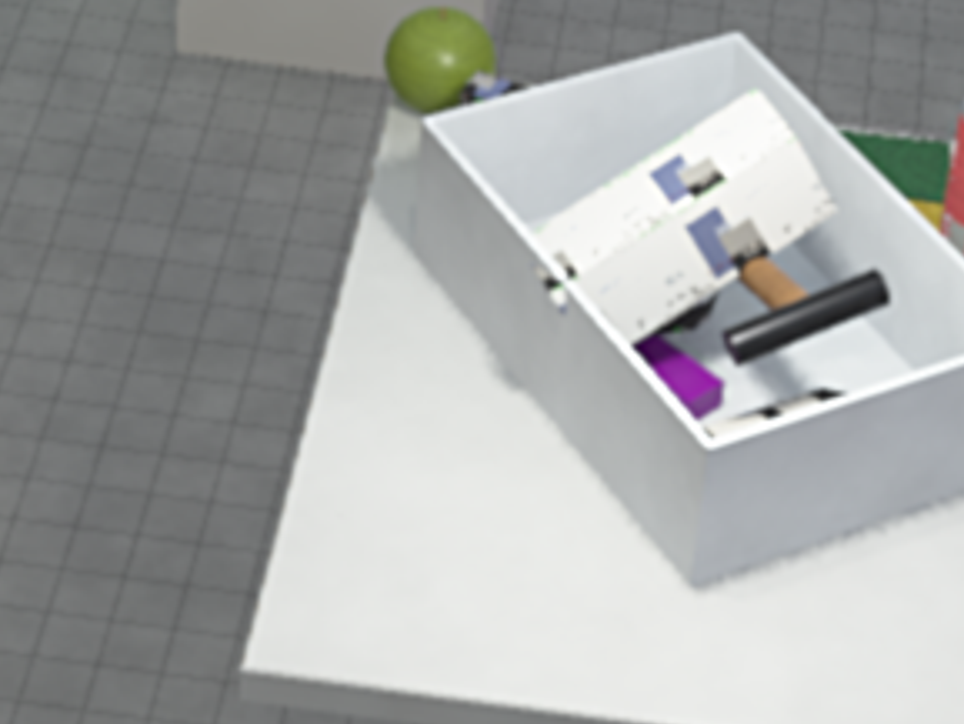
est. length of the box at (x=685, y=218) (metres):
0.17
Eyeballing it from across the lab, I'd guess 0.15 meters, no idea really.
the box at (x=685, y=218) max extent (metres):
0.17
